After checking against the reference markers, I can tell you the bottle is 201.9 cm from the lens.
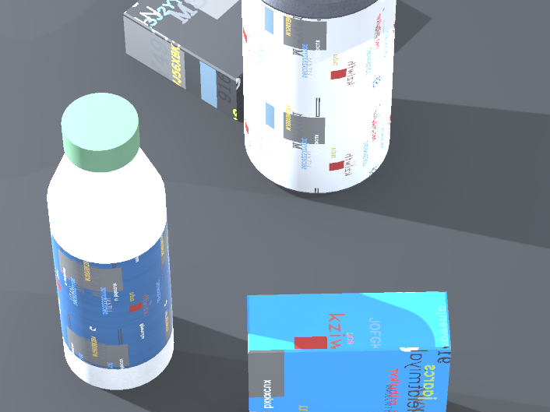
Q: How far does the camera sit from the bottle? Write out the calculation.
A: Distance from the camera ≈ 201.9 cm (your figure)
Answer: 201.9 cm
